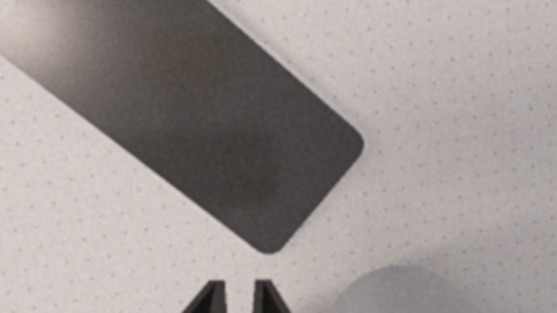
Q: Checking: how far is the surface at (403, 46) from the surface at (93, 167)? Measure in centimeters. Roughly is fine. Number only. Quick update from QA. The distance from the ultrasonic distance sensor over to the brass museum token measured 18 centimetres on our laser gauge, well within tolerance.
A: 14
